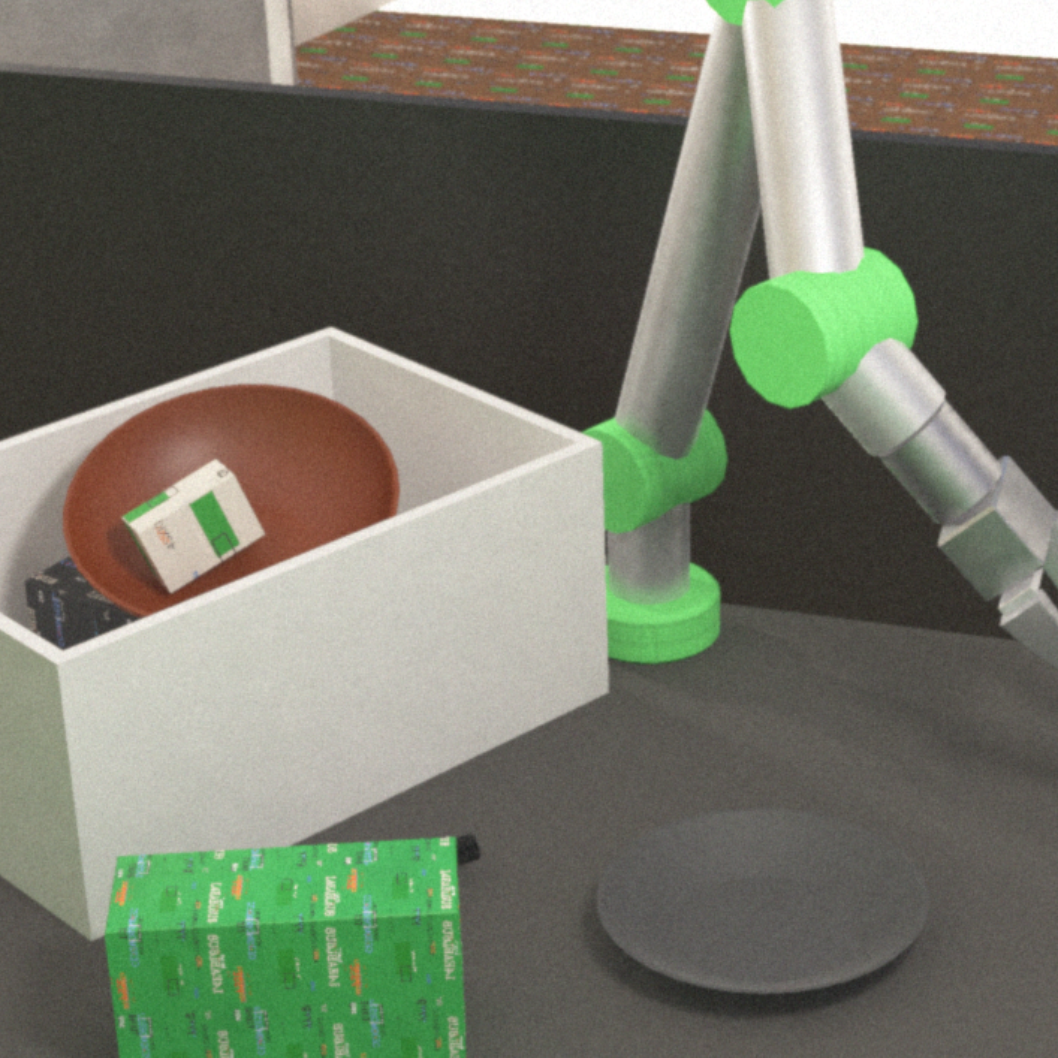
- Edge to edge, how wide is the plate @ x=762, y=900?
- 0.18 m
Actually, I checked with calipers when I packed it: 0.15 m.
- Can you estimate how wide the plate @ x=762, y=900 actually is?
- 0.15 m
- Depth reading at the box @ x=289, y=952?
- 1.18 m
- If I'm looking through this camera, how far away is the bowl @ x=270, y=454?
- 1.47 m
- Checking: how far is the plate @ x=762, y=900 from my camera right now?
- 1.32 m
